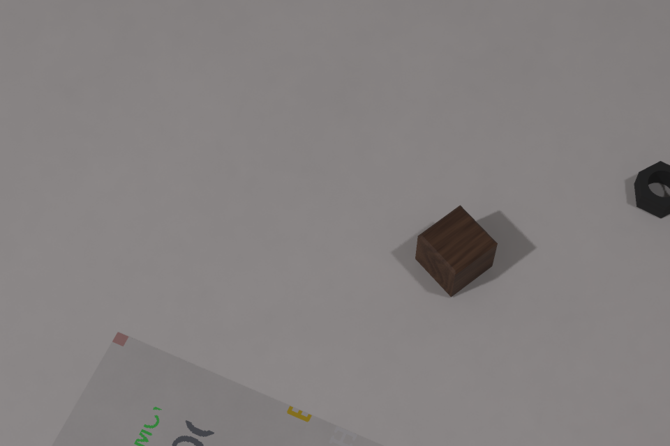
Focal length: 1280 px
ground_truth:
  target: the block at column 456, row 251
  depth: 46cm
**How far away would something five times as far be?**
230cm

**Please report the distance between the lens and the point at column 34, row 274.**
48cm

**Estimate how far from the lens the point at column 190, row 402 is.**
45cm

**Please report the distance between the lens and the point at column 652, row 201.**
48cm

